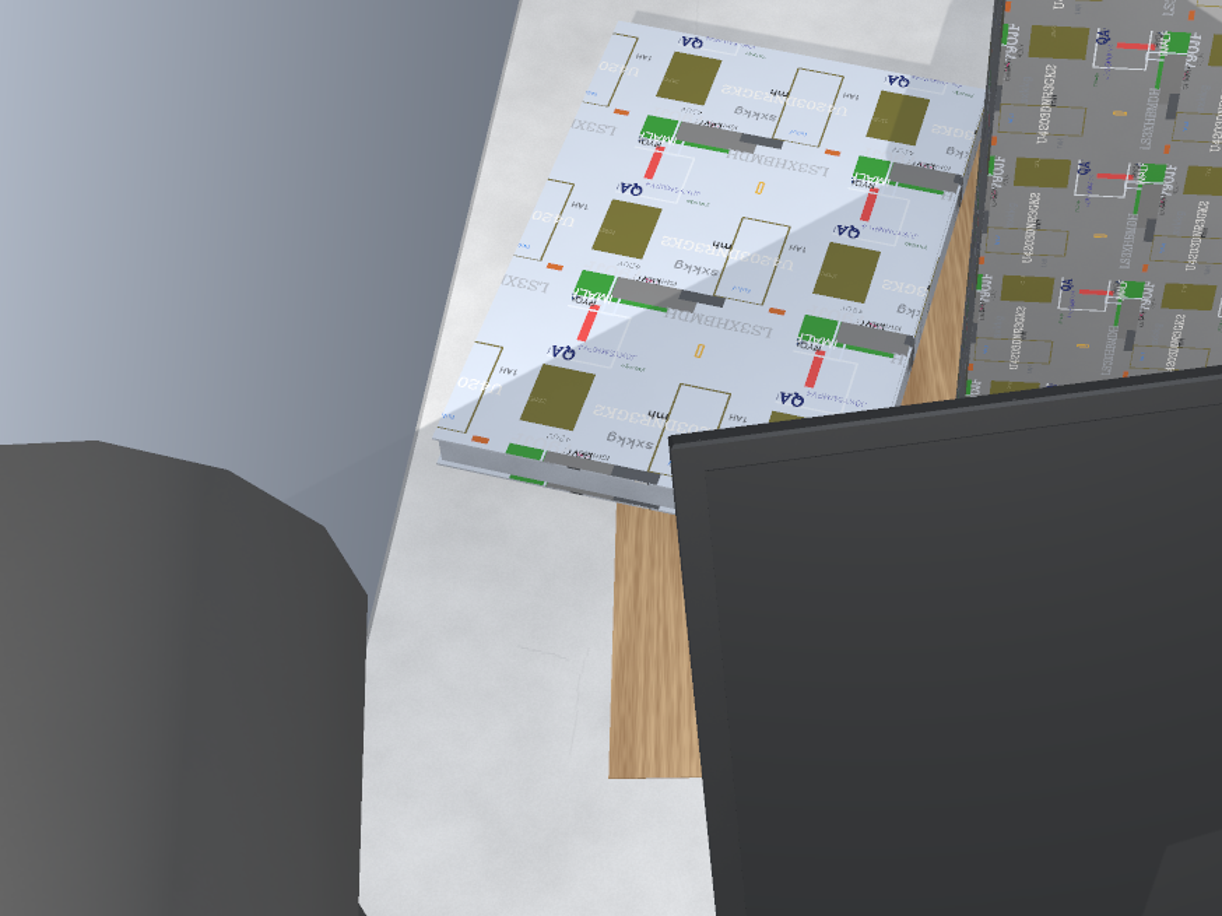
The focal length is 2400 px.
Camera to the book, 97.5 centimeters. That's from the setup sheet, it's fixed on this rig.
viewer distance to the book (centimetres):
97.5
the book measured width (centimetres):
17
